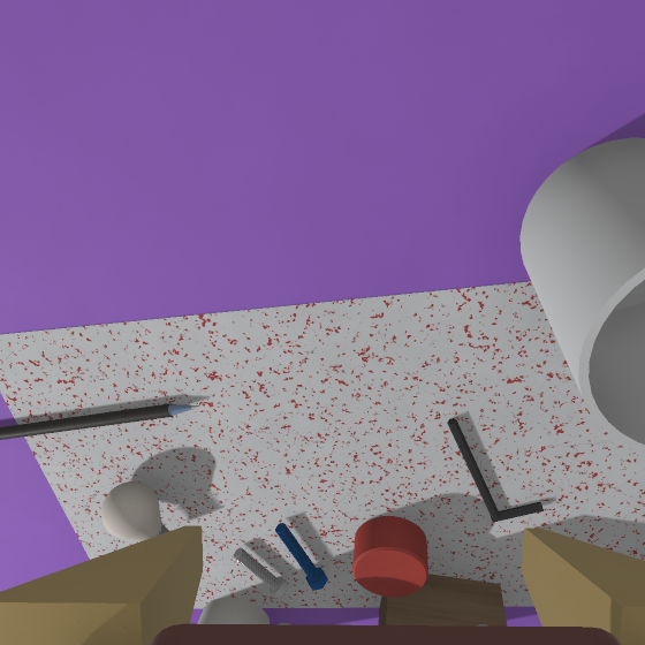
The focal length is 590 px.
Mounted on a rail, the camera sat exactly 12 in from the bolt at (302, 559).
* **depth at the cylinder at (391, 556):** 10.9 in
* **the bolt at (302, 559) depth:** 12 in
